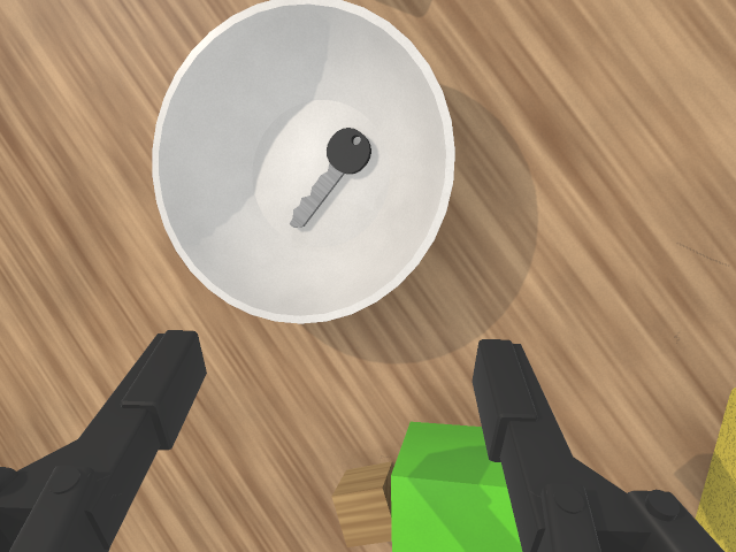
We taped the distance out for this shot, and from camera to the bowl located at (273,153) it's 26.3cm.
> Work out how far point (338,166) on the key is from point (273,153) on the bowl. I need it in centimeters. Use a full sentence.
A straight line from point (338,166) on the key to point (273,153) on the bowl would be 4.1cm long.
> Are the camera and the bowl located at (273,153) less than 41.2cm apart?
yes
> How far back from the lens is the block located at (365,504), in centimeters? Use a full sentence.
Measured from the camera, the block located at (365,504) is 24.4cm away.
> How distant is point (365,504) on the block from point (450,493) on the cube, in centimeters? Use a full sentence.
In the real scene, point (450,493) on the cube and point (365,504) on the block are separated by 6.3cm, point to point.
